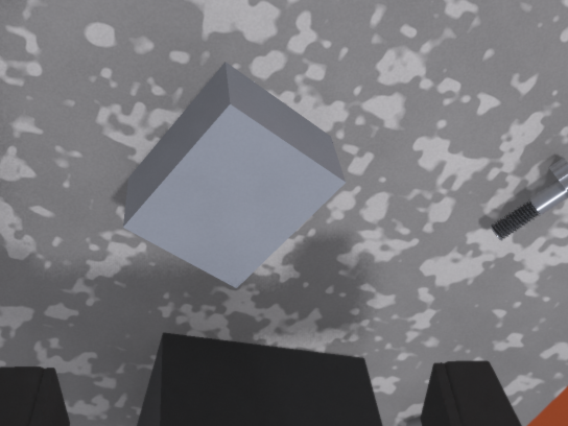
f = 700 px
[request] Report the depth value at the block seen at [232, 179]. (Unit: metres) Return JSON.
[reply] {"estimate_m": 0.17}
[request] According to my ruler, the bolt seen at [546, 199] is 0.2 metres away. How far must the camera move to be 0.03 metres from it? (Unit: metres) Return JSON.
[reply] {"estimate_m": 0.17}
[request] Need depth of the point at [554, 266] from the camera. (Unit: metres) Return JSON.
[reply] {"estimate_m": 0.23}
